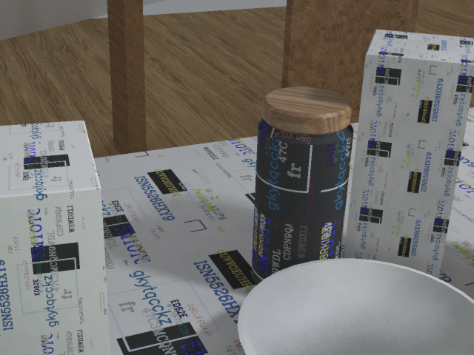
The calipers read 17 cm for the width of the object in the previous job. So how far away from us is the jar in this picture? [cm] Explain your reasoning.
True span ≈ 6.5 cm
Opposite edges: (256, 184), (347, 188)
Span in the image = sqrt((347 - 256)^2 + (188 - 184)^2) = 91 px
Focal length ≈ 720 px
Distance from the camera = focal length * true span / span in the image = 720 * 6.5 / 91 = 51.4 cm
